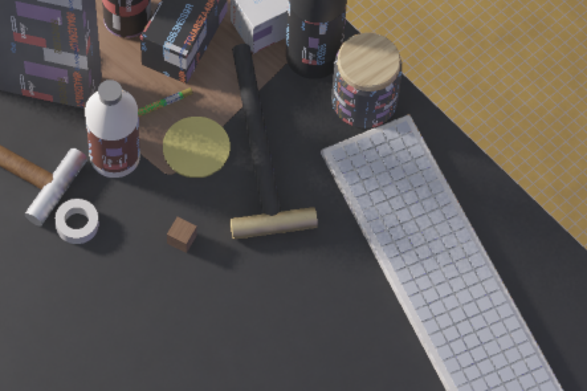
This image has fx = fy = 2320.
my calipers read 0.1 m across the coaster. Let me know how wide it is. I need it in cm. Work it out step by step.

Real size = 10.0 cm (given)
No estimate is needed, so the answer is 10.0 cm.
